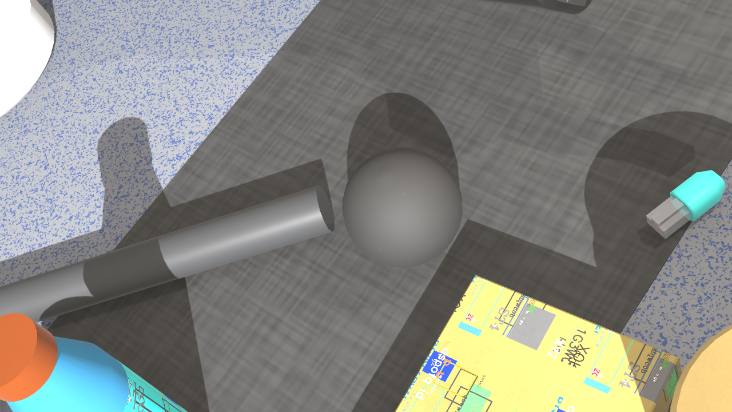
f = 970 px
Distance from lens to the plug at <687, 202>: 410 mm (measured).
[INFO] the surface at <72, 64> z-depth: 619 mm.
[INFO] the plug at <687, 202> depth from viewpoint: 410 mm.
